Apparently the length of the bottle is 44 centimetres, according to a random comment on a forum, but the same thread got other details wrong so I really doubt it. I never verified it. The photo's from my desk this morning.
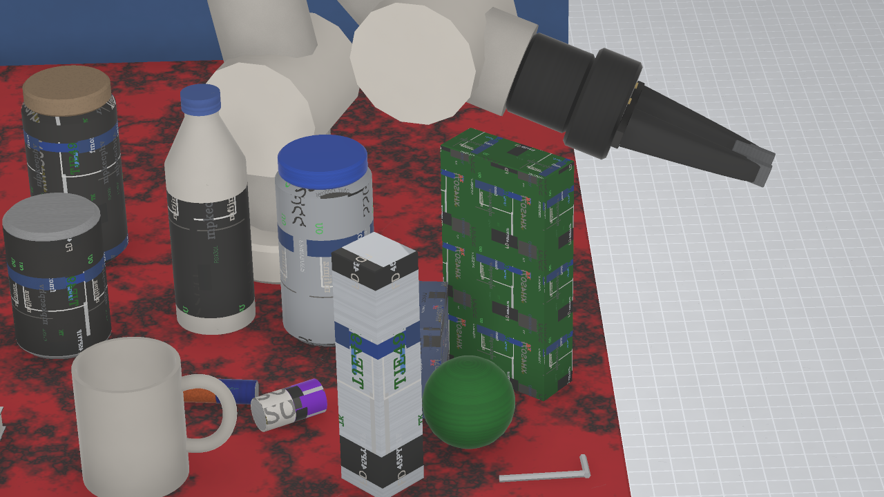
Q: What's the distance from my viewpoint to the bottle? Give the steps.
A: Real size: about 20.0 cm
Endpoints: (199, 83), (218, 334)
Apparent size = sqrt((218 - 199)^2 + (334 - 83)^2) = 252 px
Focal length: about 2420 px
Depth = focal length * real size / apparent size = 2420 * 20.0 / 252 = 192.1 cm
